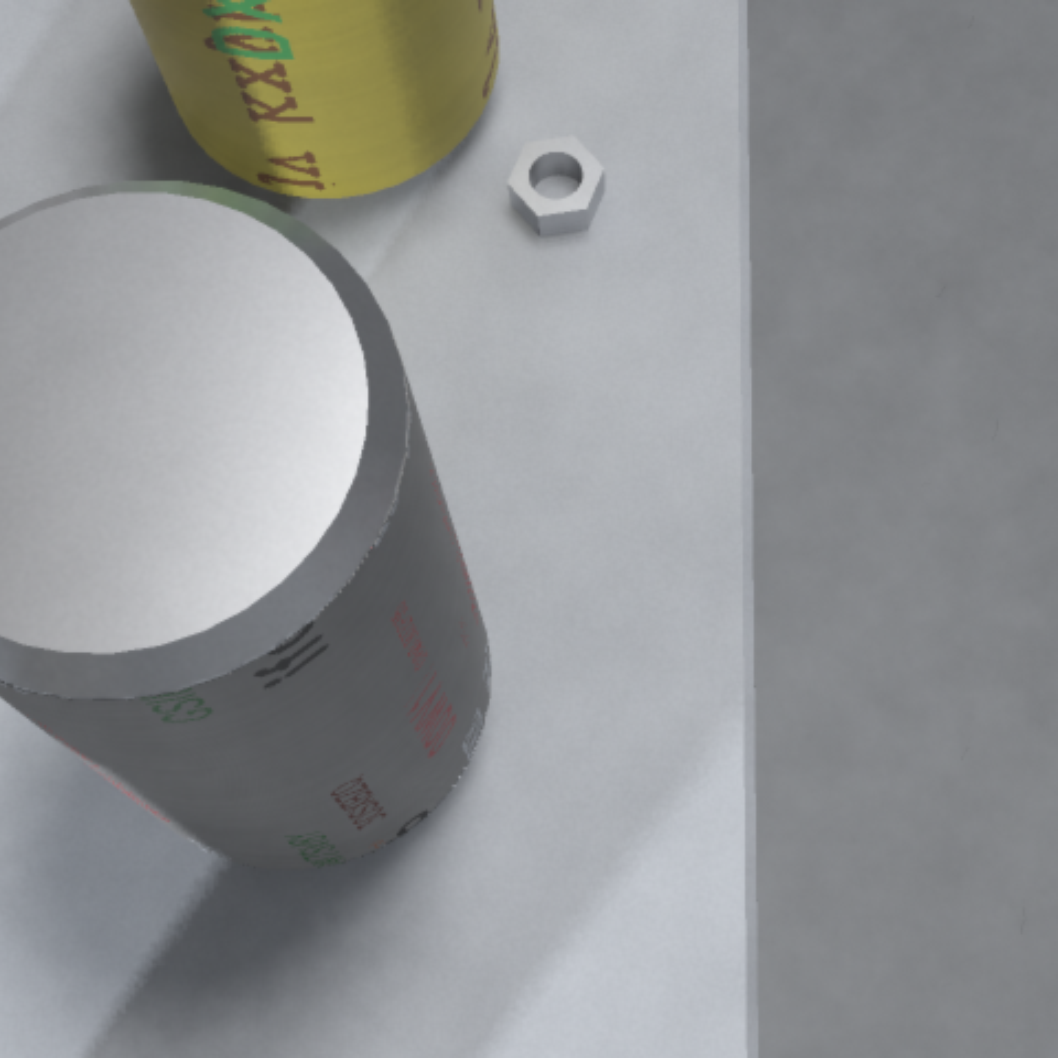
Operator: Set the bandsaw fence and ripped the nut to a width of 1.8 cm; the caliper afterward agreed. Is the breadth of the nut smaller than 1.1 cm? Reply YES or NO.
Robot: NO
